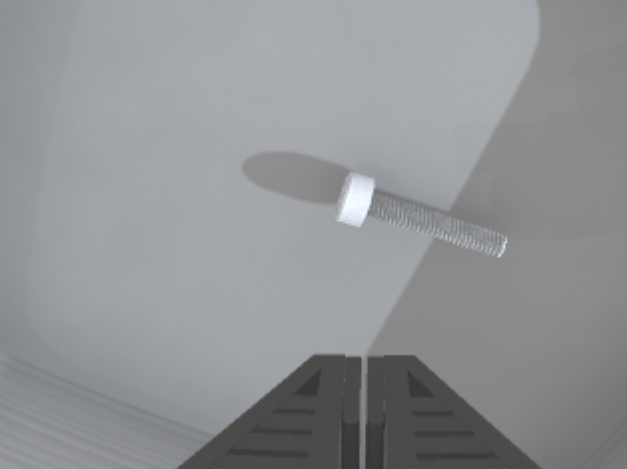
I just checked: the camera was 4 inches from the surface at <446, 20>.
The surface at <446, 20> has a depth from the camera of 4 inches.
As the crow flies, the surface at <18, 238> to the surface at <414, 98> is 3.5 inches.
